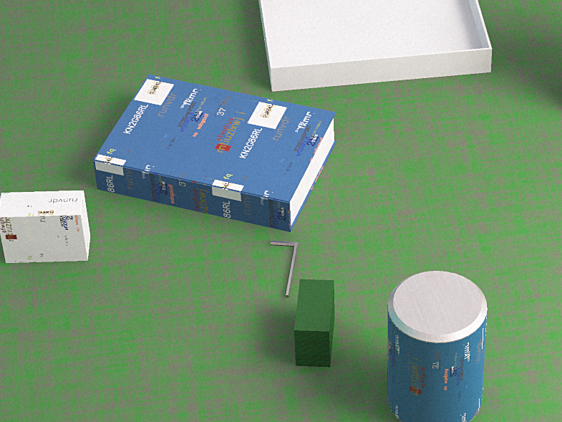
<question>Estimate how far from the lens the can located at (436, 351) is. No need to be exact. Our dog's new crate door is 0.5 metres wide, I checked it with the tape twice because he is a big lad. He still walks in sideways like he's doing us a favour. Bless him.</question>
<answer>Around 1.3 metres.</answer>
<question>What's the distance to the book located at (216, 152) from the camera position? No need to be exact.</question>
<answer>Around 1.6 metres.</answer>
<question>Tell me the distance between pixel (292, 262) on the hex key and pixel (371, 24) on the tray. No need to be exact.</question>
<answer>Around 0.3 metres.</answer>
